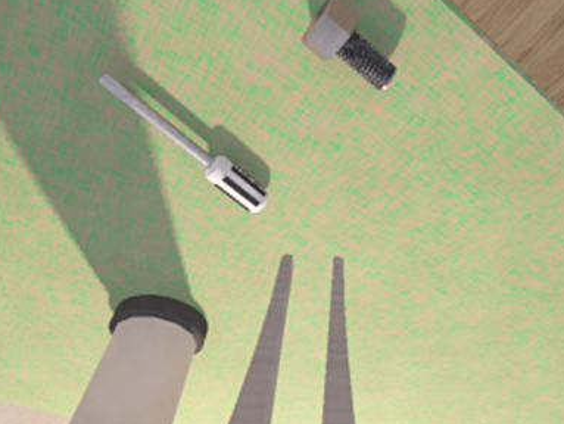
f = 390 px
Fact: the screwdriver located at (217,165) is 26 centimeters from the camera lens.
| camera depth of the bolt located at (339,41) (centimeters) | 19 |
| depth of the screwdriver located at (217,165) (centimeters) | 26 |
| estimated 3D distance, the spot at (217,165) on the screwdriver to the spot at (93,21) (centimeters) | 10 |
